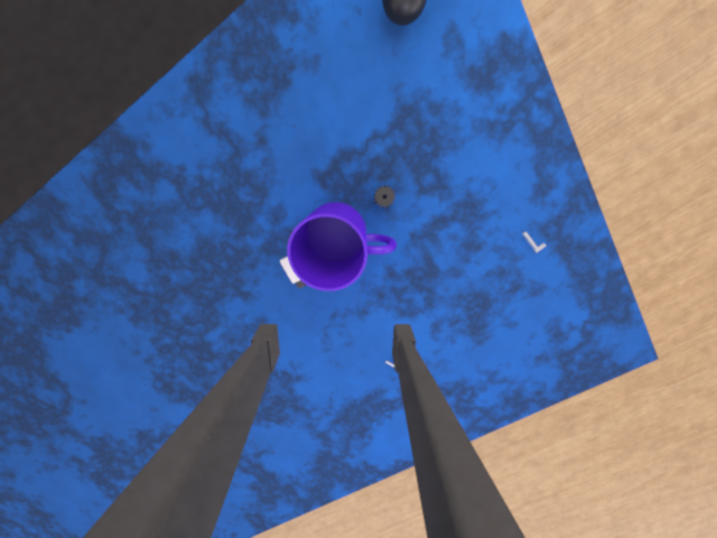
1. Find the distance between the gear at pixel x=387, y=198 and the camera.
382 mm
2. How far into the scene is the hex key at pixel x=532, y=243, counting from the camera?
408 mm
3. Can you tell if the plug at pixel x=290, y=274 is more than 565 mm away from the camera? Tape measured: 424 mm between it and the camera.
No
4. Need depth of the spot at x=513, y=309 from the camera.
449 mm
